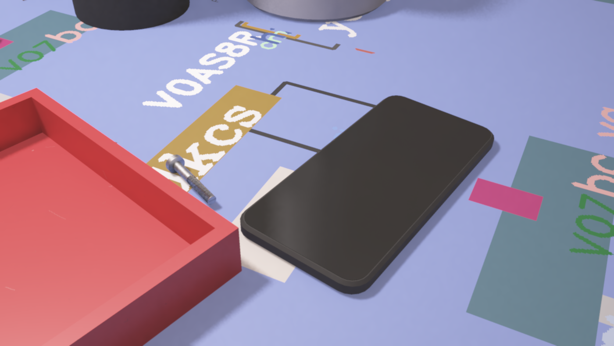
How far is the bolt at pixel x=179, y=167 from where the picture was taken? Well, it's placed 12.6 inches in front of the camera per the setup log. 12.6 inches
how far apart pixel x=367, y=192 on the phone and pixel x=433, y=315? 2.9 inches
